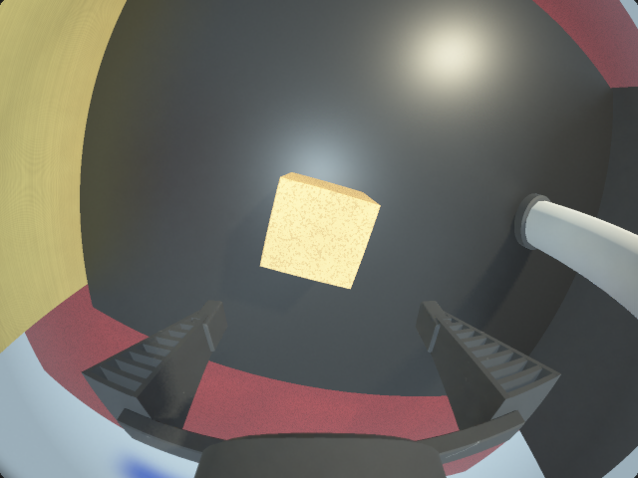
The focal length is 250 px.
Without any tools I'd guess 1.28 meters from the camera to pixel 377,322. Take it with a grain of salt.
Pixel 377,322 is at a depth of 0.35 meters.
